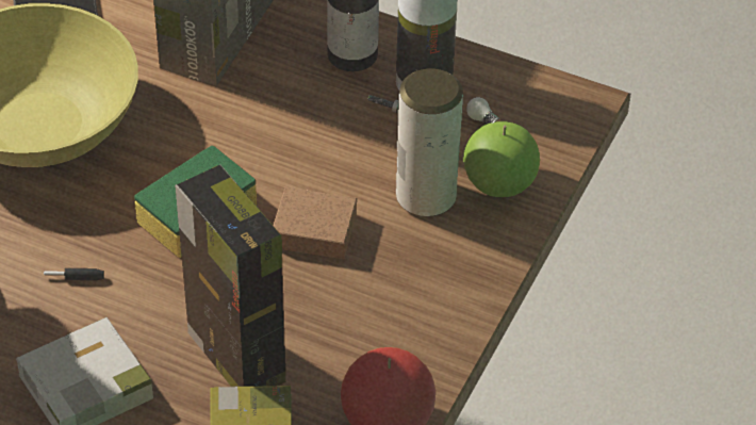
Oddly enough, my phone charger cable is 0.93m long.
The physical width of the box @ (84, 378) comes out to 0.09m.
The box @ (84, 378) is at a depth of 1.73m.
